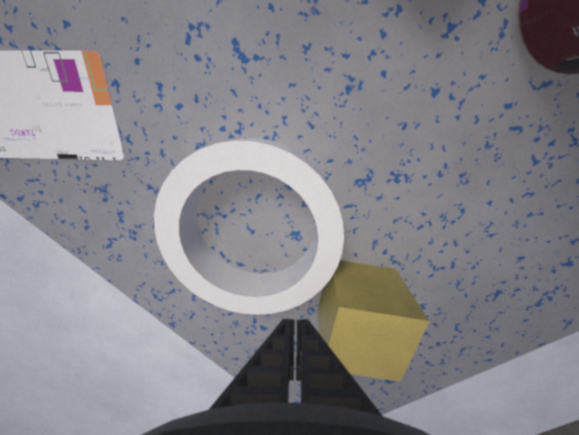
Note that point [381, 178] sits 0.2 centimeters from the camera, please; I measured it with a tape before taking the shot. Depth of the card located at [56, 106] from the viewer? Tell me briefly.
Around 12.9 centimeters.
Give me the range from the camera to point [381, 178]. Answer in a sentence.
I think there's been a mix-up: it looks like 13.4 centimeters, not 0.2 centimeters.
